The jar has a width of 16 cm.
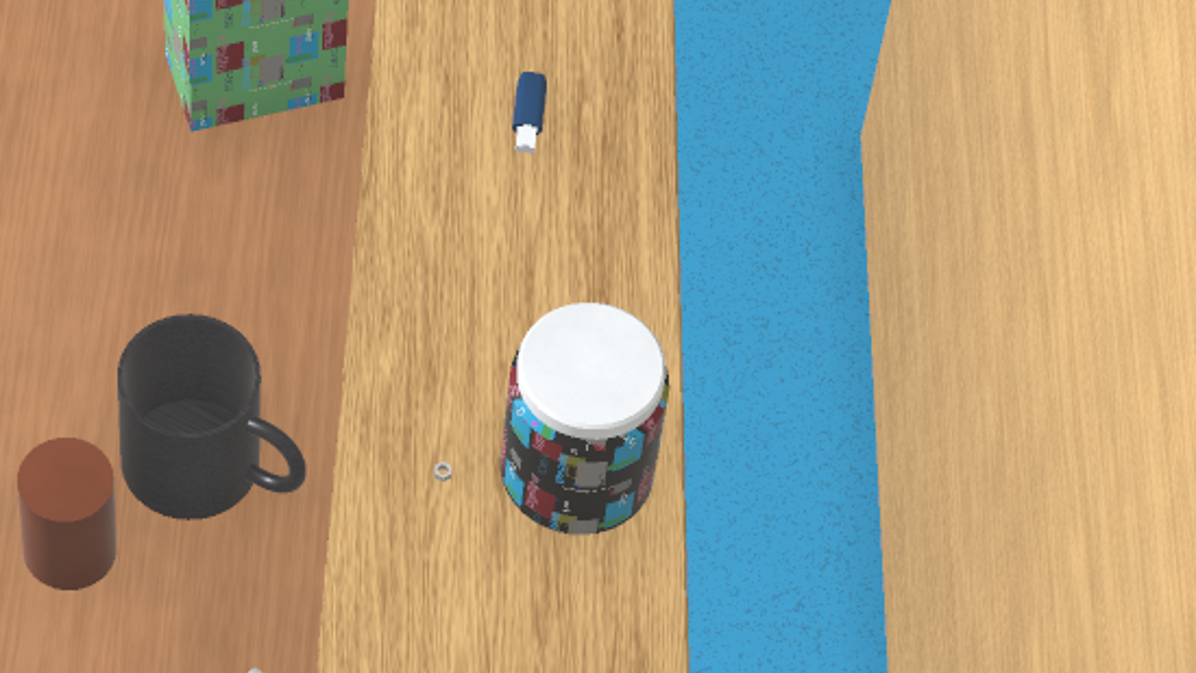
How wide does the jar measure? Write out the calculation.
True span = 16.0 cm (from the question)
Answer: 16.0 cm
